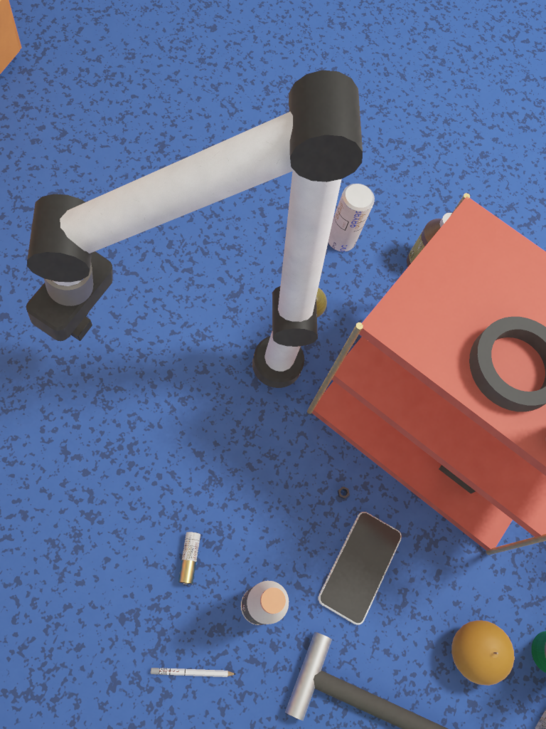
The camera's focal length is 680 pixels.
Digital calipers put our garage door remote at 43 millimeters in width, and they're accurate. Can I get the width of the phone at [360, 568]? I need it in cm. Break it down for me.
Distance: about 100.9 cm
Opposite edges: (337, 556), (382, 579)
Apparent size = sqrt((382 - 337)^2 + (579 - 556)^2) = 51 px
Physical size = distance * apparent size / focal length = 100.9 * 51 / 680 = 7.6 cm
